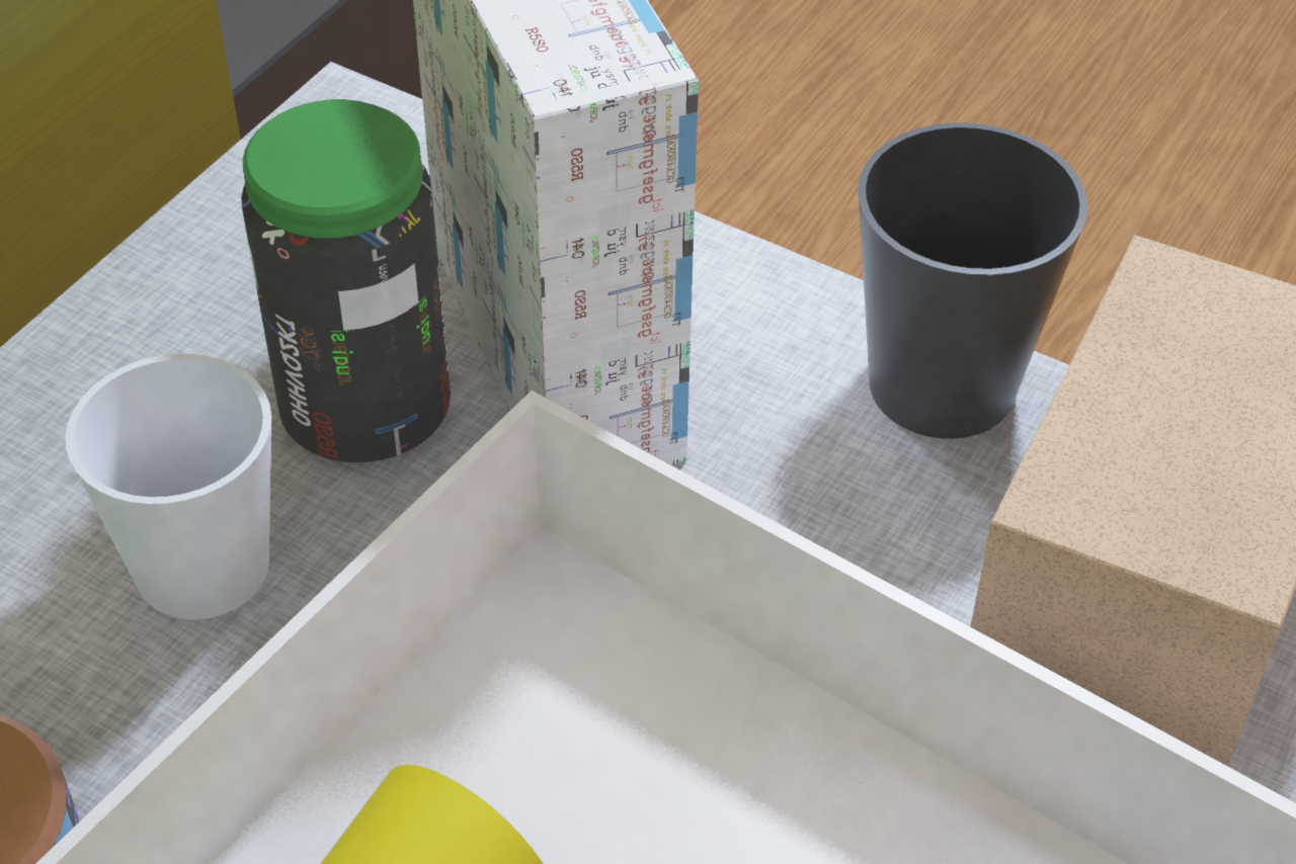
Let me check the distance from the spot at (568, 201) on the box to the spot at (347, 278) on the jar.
Roughly 9.7 cm.

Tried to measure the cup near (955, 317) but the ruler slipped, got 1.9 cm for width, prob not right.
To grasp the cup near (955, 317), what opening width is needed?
About 7.9 cm across.

